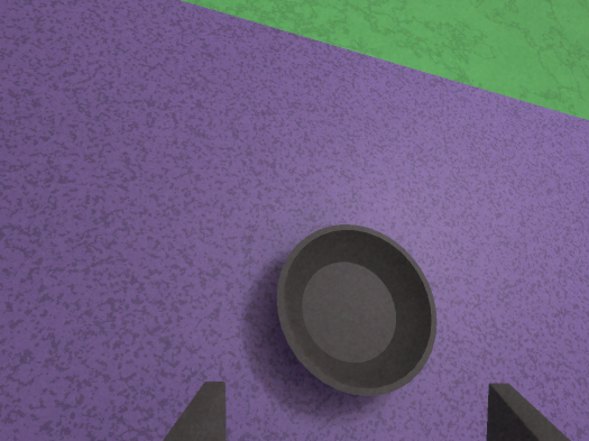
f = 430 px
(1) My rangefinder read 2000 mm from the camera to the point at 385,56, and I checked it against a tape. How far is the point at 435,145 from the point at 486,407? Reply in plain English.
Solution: I get 199 mm.
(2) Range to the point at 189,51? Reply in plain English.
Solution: The depth is 312 mm.
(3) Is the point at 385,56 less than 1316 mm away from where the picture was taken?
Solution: No.
